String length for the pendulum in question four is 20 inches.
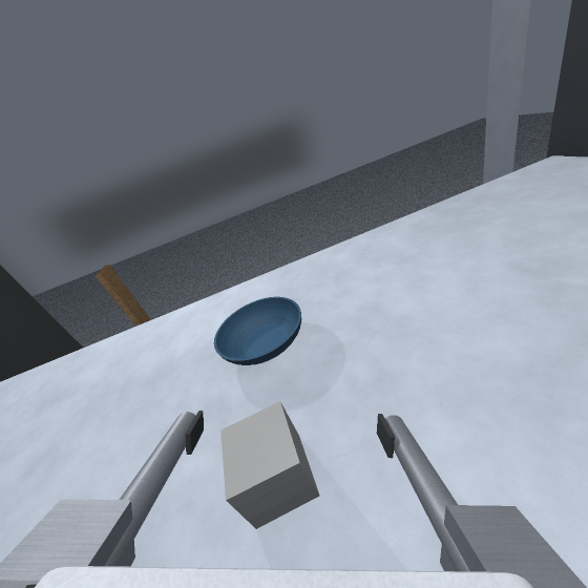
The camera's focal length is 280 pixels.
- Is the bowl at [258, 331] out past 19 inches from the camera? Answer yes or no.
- no
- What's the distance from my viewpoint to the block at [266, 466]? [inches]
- The block at [266, 466] sits about 7 inches away.
